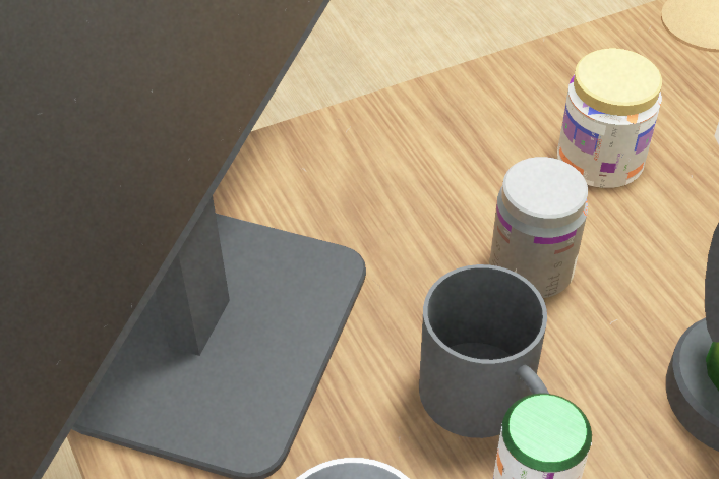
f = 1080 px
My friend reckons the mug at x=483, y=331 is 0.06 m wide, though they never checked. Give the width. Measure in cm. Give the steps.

Depth ≈ 73.4 cm
Edges: (421, 351), (540, 351)
Apparent size = 540 − 421 = 119 px
True size = depth × apparent size ÷ focal length = 73.4 × 119 ÷ 1080 = 8.1 cm
